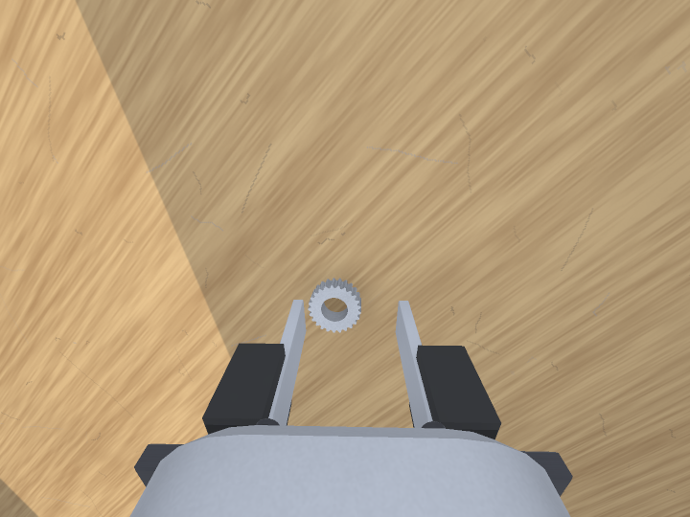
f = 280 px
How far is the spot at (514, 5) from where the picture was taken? ~10.3 cm.
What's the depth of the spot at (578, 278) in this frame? ~13.4 cm.
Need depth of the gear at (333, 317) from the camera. ~14.4 cm.
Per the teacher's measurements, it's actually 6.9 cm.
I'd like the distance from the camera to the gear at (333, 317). 6.9 cm.
